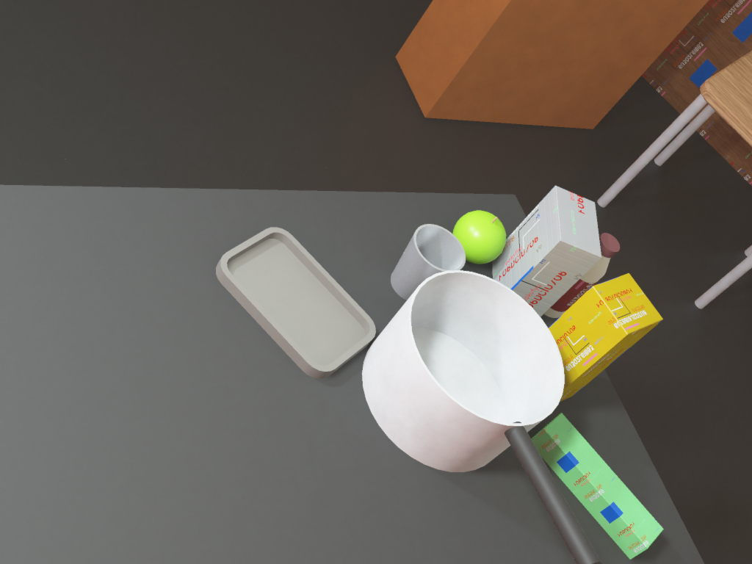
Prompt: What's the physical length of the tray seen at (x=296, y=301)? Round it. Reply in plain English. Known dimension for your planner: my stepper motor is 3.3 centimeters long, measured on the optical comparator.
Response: Somewhere around 18 centimeters.

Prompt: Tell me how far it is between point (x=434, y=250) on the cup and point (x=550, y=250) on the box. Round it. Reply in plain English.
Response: Looks like 14 centimeters.

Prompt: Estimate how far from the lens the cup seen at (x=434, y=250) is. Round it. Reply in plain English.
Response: It's roughly 135 centimeters from the lens.

